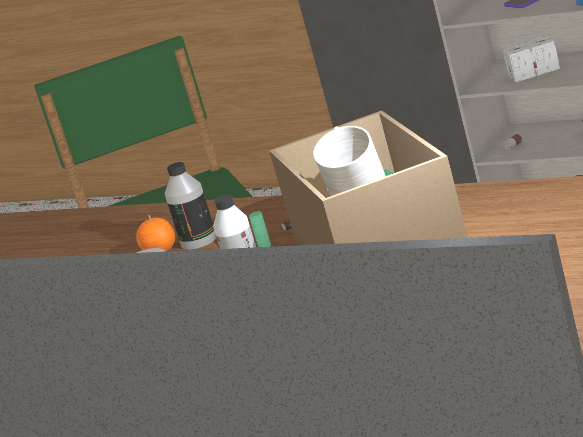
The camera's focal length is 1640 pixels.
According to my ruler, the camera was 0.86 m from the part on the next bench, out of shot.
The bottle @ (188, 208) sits 2.8 m from the camera.
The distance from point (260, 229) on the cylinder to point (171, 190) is 0.18 m.
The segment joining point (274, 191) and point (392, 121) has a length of 3.01 m.
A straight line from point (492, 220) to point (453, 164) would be 2.47 m long.
